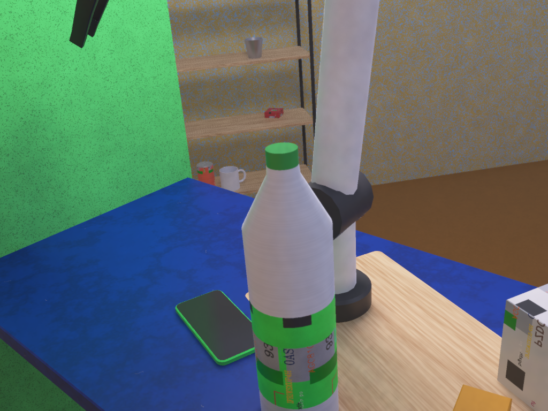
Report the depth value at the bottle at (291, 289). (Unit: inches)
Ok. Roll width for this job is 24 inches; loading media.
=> Roughly 21.4 inches from the viewpoint.
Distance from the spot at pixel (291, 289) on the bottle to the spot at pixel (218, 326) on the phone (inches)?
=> Just about 11.2 inches.
